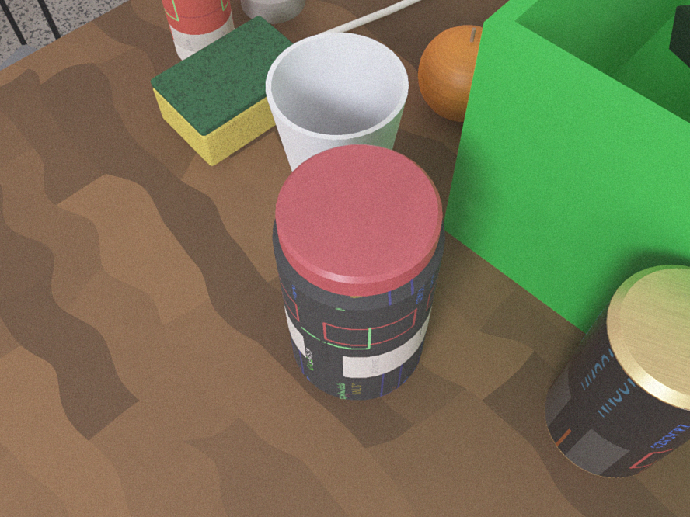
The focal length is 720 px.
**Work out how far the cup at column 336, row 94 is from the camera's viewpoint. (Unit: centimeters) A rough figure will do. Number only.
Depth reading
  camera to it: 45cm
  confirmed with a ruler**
45

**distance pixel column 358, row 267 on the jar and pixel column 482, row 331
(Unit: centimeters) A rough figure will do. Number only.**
16

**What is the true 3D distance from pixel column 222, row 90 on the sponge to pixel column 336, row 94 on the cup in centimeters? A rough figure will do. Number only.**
8

